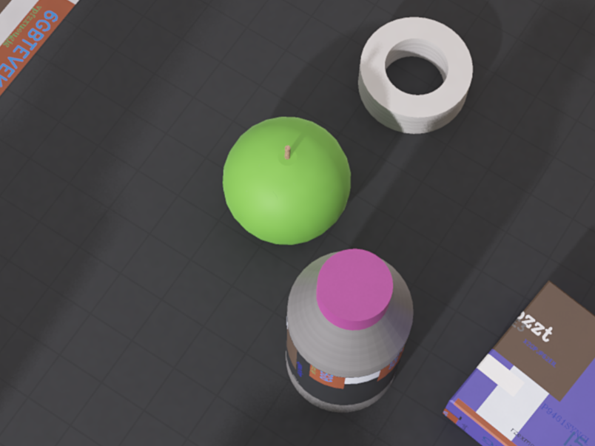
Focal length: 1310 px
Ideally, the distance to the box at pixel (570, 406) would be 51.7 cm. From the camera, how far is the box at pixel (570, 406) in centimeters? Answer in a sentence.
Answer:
The camera is 58.6 cm from the box at pixel (570, 406).
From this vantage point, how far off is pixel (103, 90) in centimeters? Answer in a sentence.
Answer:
I'd say 66.8 cm.
